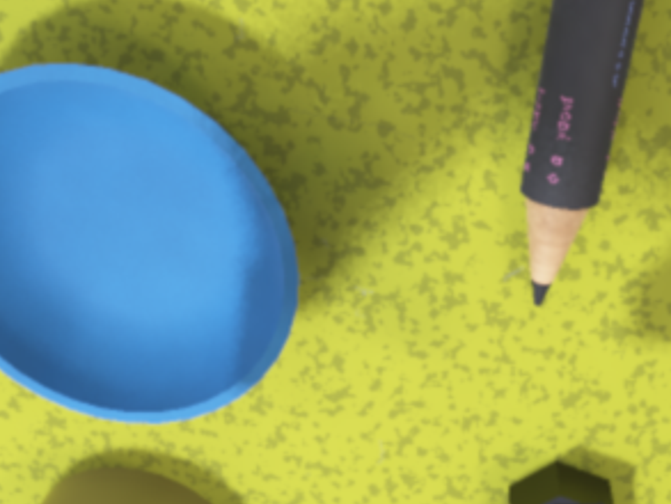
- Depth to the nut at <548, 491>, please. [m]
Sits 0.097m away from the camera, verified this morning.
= 0.097
